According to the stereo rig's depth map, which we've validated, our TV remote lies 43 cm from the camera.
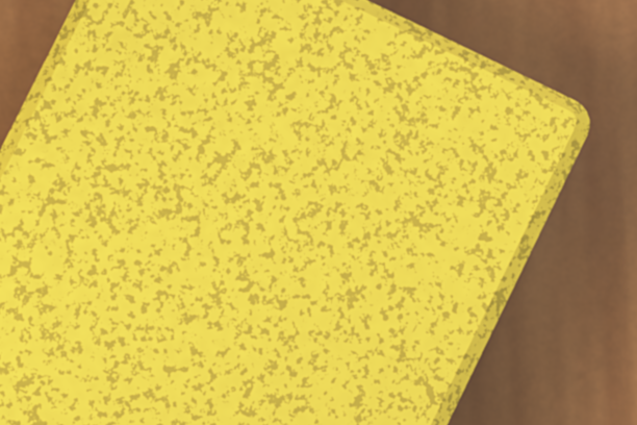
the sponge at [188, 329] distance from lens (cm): 52.9
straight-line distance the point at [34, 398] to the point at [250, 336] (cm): 3
